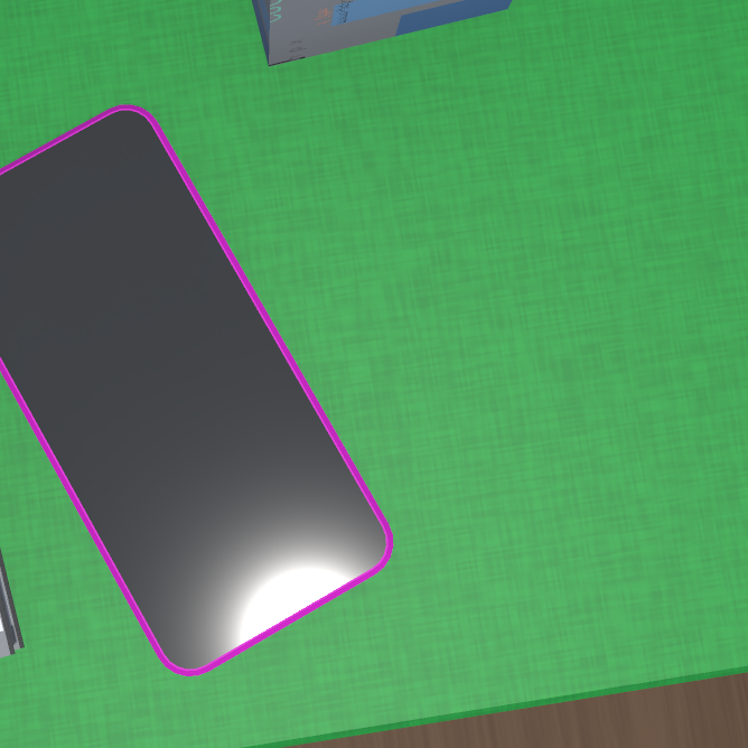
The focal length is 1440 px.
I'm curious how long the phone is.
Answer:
about 5.6 inches
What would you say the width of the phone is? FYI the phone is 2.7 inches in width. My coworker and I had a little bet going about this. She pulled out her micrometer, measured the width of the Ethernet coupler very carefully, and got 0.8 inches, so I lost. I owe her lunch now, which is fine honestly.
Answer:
2.7 inches
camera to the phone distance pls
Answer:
about 14.9 inches
